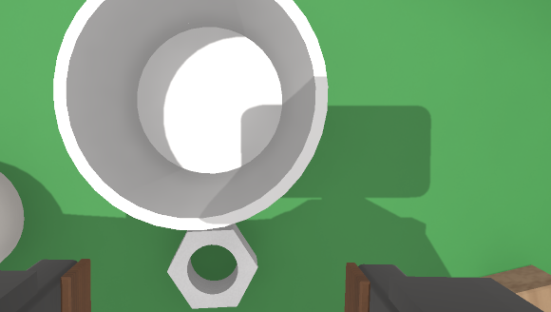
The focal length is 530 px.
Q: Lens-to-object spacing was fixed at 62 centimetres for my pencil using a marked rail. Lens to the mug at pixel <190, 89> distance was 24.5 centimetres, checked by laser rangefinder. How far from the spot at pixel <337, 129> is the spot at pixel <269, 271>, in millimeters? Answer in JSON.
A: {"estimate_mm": 77}
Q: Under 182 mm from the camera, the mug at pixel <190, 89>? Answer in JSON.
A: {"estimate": false}
